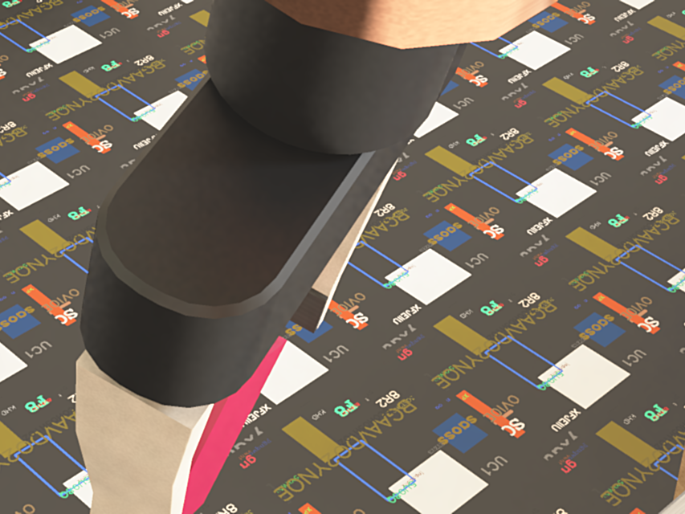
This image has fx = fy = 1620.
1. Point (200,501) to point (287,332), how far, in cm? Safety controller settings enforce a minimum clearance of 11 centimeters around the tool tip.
159.4 centimetres
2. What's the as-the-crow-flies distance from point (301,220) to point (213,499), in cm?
158.6 centimetres
